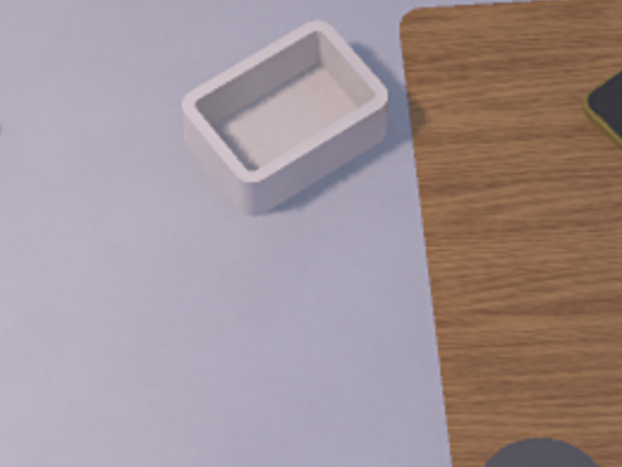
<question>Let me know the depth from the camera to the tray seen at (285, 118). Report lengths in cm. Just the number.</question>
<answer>122.8</answer>
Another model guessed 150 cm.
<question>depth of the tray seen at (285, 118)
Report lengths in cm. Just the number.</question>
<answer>122.8</answer>
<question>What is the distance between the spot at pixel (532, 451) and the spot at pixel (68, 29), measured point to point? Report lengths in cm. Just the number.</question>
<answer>38</answer>
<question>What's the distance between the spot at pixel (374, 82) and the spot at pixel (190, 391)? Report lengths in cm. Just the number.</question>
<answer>20.4</answer>
